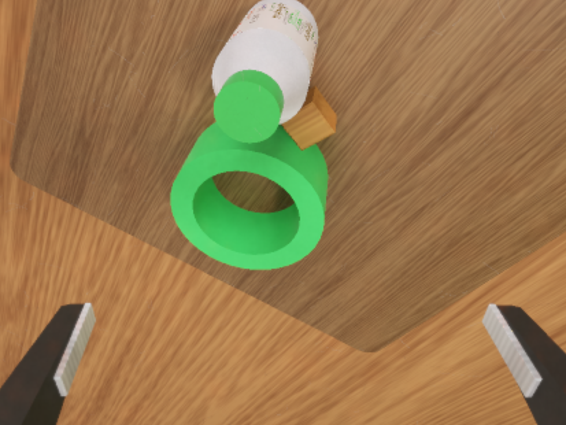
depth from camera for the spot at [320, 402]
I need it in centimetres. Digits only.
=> 54.7
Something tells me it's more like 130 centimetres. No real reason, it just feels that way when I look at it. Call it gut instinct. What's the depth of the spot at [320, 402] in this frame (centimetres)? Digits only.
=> 54.7
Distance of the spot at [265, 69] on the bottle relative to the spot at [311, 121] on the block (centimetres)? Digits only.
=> 8.5
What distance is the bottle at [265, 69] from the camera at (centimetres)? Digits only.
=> 18.9
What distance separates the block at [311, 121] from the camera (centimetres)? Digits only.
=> 27
